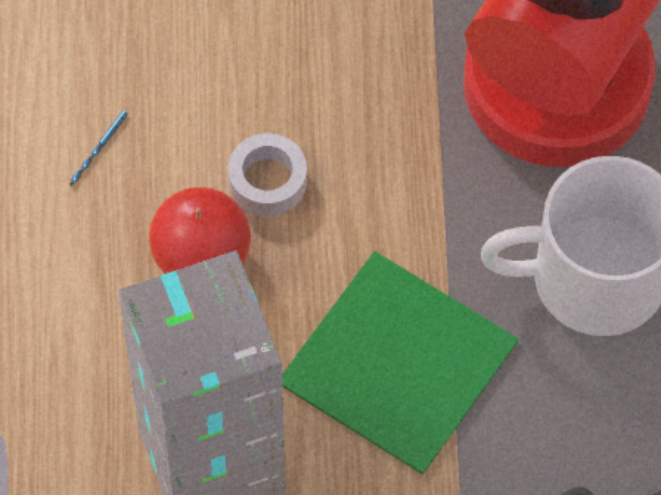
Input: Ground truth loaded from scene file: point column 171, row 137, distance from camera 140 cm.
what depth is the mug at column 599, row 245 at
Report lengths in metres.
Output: 1.37 metres
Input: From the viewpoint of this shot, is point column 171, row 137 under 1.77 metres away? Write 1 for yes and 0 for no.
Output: 1
